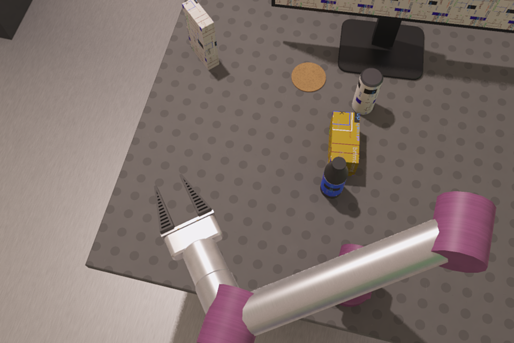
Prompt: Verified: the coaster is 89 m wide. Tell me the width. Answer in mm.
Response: It looks closer to 89 millimeters, so I'd double-check that 89 m.

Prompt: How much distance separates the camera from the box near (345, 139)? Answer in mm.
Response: It's about 1220 millimeters away.

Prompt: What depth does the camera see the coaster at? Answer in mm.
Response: Around 1373 millimeters.

